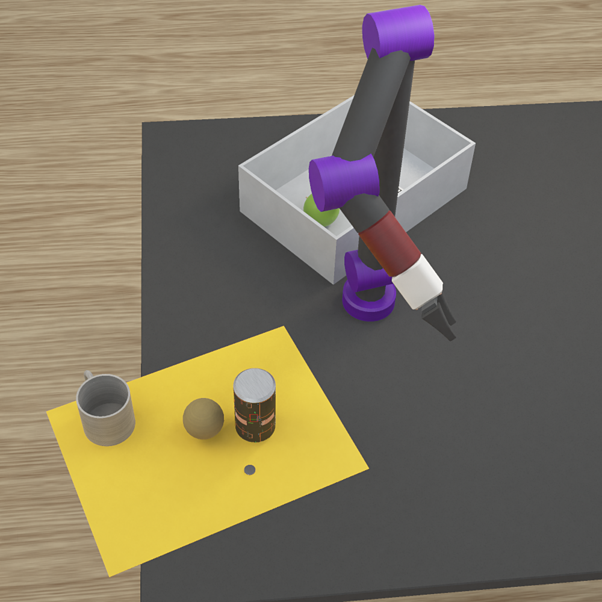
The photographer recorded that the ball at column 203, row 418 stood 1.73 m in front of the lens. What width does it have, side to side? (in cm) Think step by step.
Depth = 173.0 cm (as stated)
Edges: (182, 418), (223, 418)
Apparent span = 223 − 182 = 41 px
Focal length ≈ 1010 px
Actual span = depth × apparent span ÷ focal length = 173.0 × 41 ÷ 1010 = 7.0 cm
